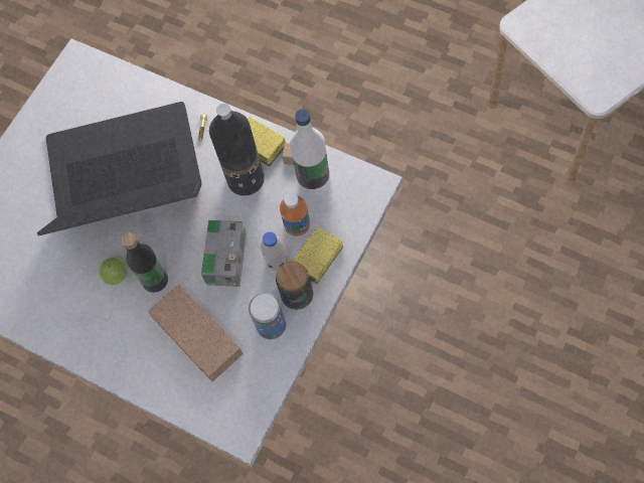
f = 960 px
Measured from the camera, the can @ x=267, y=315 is 2 meters away.
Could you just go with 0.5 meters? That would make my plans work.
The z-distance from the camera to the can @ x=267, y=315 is 2 meters.
